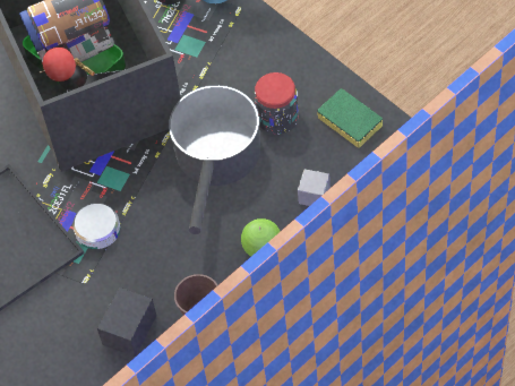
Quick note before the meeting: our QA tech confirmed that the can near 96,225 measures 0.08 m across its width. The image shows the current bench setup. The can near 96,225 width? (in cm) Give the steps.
True size ≈ 8.0 cm (your figure)
Answer: 8.0 cm
